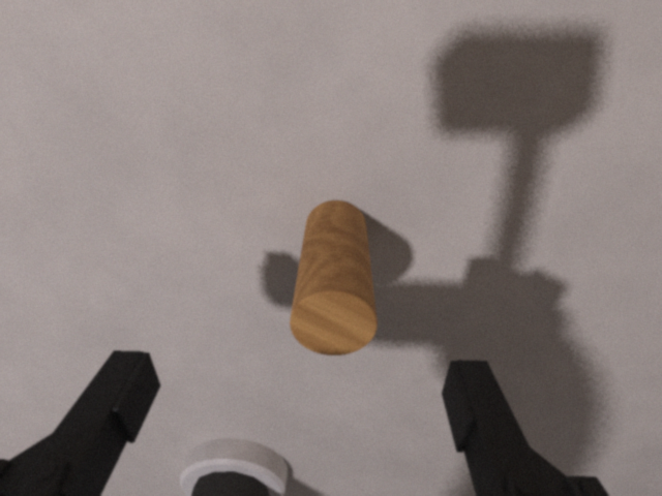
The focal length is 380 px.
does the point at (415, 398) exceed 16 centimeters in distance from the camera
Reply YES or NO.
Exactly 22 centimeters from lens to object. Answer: YES.
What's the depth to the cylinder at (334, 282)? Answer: Around 10.7 centimeters.
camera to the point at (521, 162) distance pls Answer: Around 14.4 centimeters.
